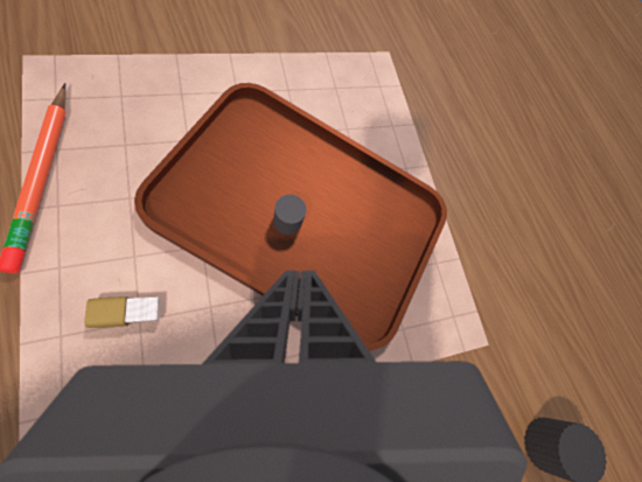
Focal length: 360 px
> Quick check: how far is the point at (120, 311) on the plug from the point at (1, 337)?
around 68 mm
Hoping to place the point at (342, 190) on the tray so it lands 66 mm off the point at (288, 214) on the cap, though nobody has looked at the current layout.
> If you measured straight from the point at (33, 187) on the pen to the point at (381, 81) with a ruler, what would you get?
around 285 mm
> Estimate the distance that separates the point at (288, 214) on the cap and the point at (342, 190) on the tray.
around 60 mm
